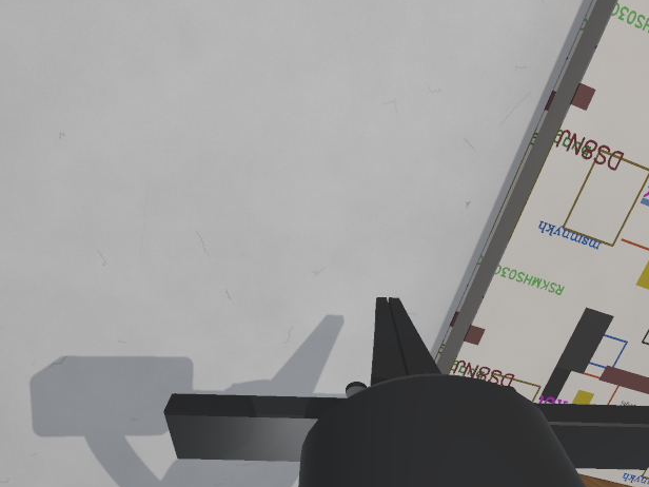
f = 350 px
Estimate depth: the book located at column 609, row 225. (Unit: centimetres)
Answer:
15.7
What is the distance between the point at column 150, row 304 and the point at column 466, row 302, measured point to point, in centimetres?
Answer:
15.4
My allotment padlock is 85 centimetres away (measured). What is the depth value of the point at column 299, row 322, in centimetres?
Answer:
17.5
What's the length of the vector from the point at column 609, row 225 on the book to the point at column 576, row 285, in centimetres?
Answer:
3
